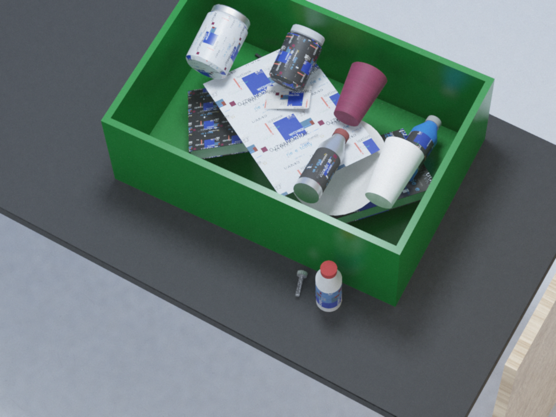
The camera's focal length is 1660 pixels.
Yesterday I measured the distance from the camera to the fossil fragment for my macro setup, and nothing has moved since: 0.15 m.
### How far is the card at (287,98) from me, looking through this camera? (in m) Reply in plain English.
Maybe 3.11 m.

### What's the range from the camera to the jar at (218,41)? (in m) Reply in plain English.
Estimated at 3.08 m.

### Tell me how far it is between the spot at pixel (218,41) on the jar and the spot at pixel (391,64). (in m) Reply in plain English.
Roughly 0.33 m in a straight line.

